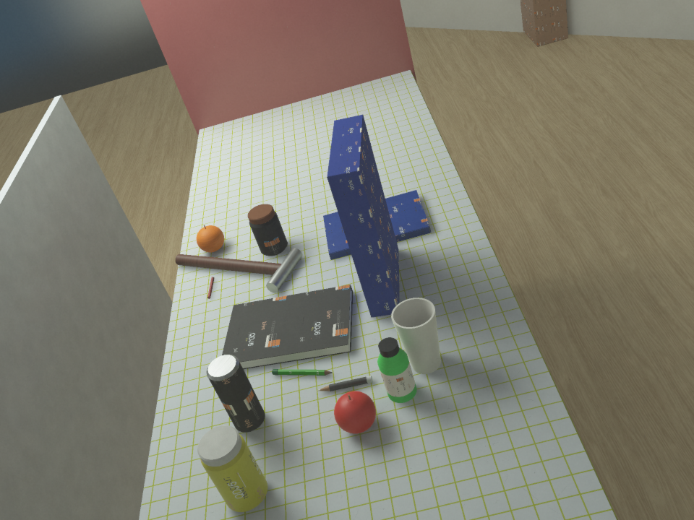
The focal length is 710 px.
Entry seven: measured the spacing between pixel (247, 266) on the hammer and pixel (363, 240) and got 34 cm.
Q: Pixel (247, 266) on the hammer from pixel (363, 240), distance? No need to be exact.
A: 34 cm
